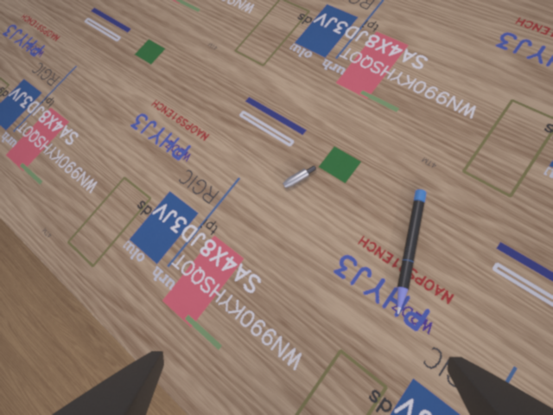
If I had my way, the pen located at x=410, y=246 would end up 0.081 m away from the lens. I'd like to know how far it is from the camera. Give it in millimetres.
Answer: 327 millimeters
